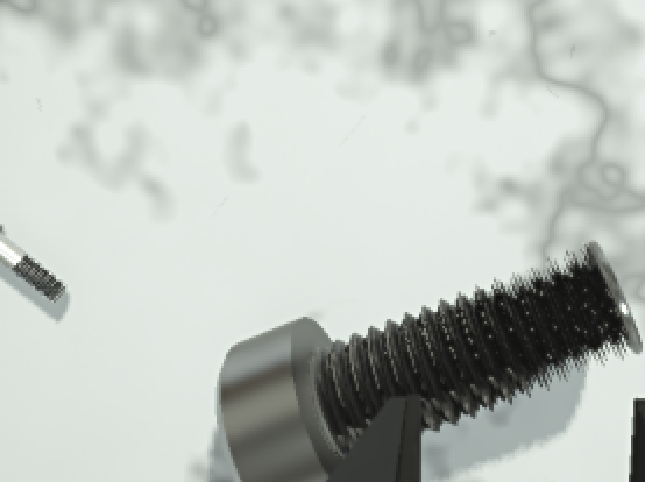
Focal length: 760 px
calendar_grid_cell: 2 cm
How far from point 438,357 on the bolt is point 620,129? 5 cm
